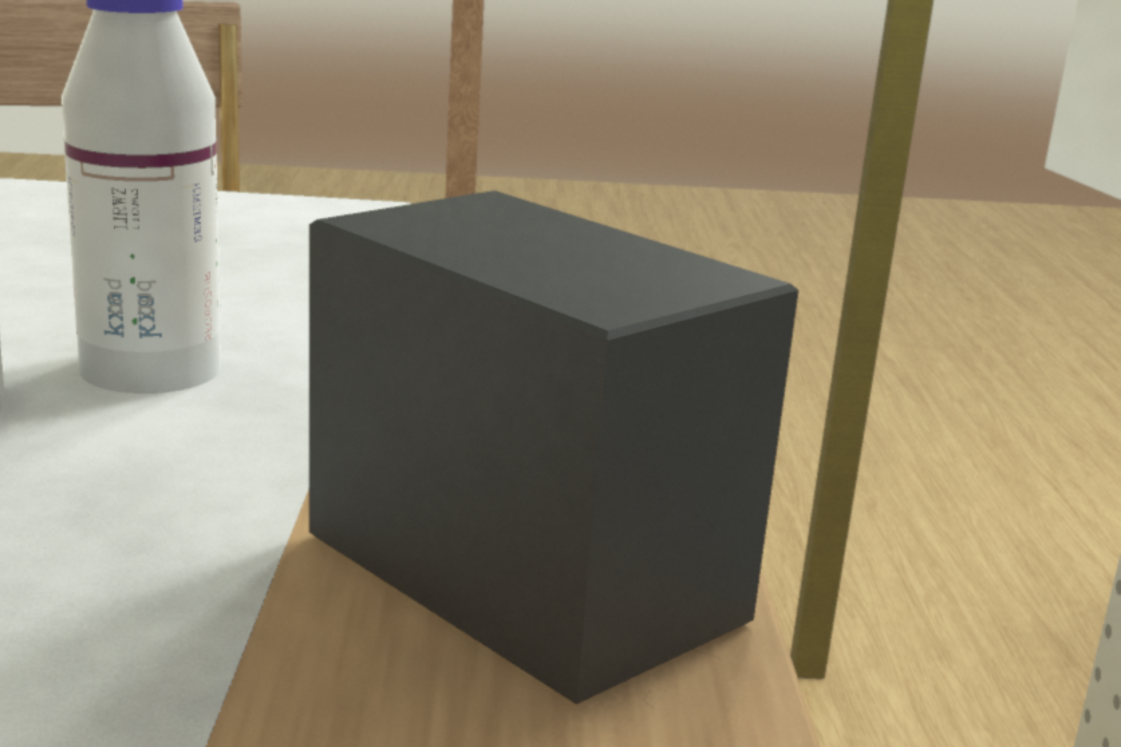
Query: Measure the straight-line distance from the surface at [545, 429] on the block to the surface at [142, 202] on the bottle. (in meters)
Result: 0.207 m
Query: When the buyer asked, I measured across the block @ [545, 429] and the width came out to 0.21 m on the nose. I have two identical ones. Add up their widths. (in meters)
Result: 0.42 m
